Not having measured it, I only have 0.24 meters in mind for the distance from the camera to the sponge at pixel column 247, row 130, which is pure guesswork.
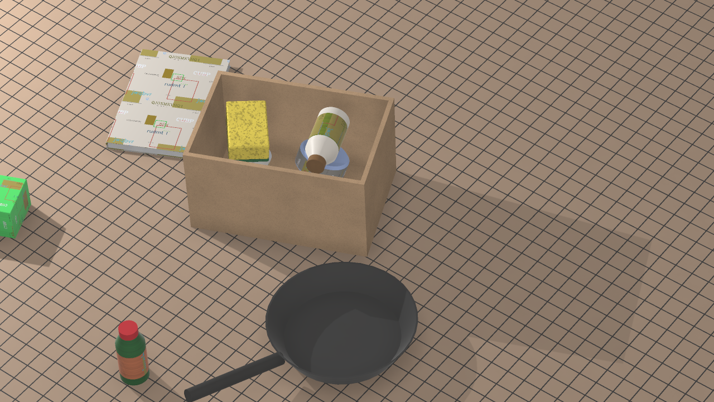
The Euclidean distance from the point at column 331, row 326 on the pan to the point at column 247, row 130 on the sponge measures 0.35 meters.
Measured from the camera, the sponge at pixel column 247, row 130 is 4.05 meters away.
